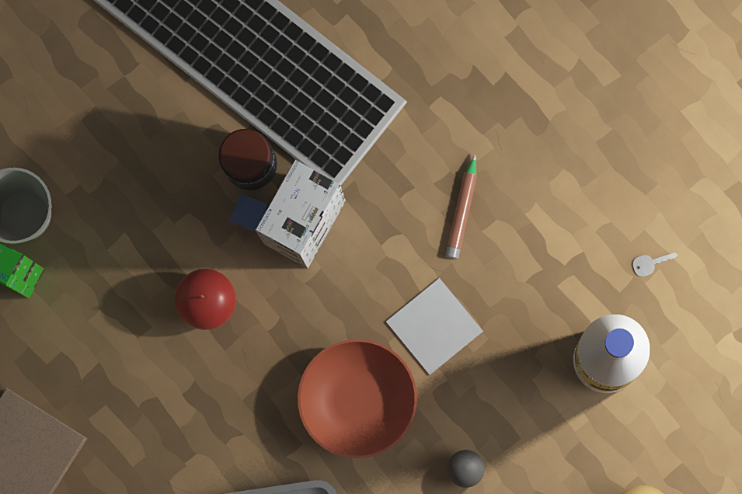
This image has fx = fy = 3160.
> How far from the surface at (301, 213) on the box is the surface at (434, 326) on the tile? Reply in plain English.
roughly 0.24 metres
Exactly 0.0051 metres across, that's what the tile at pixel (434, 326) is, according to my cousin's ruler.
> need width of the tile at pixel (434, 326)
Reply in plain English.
Roughly 0.08 metres. The 0.0051 metres figure must have the wrong number or unit.
